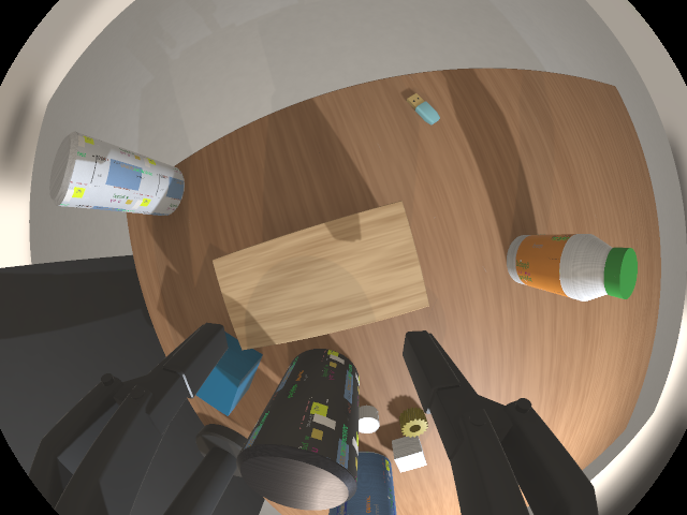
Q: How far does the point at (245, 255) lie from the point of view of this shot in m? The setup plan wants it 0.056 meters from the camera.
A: 0.119 meters.
